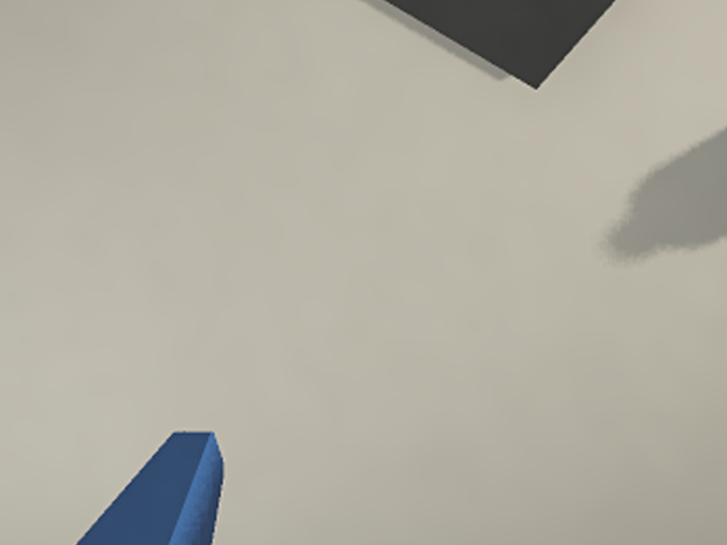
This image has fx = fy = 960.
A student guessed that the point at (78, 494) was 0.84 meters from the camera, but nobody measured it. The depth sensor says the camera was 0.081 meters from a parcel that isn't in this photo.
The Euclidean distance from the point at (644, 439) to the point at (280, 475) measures 0.3 meters.
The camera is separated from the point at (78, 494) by 0.86 meters.
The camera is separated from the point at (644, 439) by 0.76 meters.
